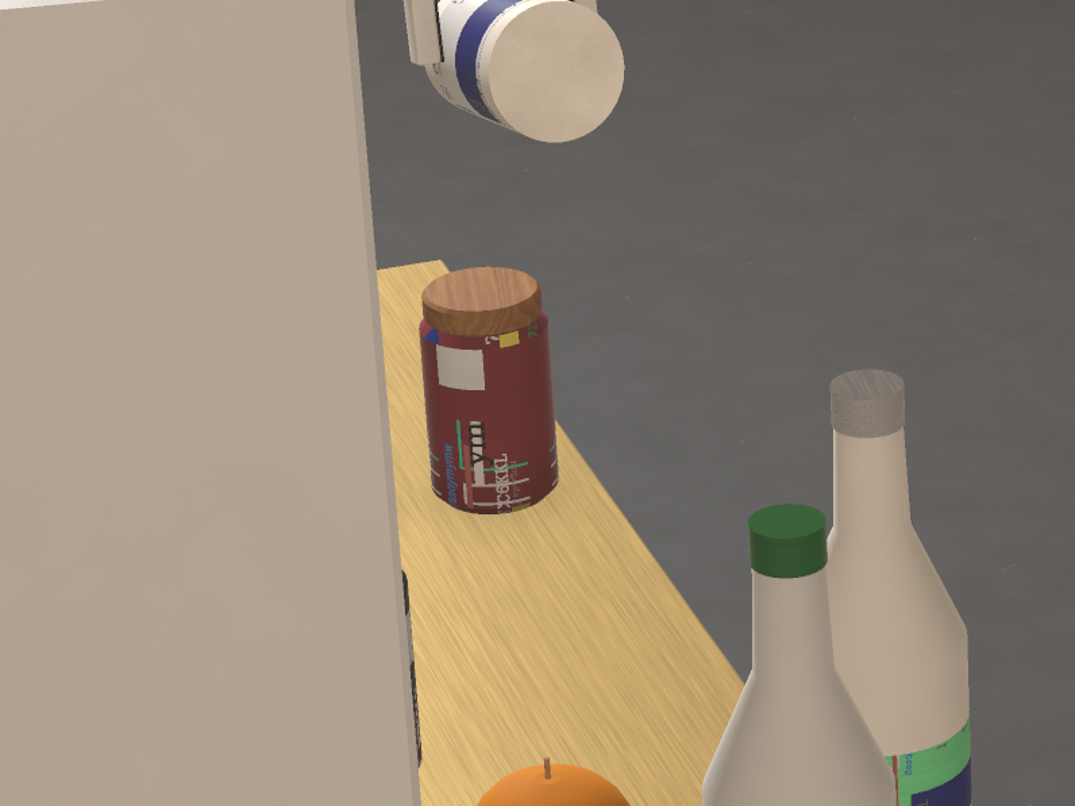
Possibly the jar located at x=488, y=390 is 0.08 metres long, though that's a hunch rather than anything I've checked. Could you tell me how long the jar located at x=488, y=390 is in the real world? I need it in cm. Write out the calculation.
Depth ≈ 249.5 cm
Edge pixels: (479, 267), (496, 514)
Apparent size = sqrt((496 - 479)^2 + (514 - 267)^2) = 248 px
Focal length ≈ 4730 px
Real size = depth * apparent size / focal length = 249.5 * 248 / 4730 = 13.1 cm
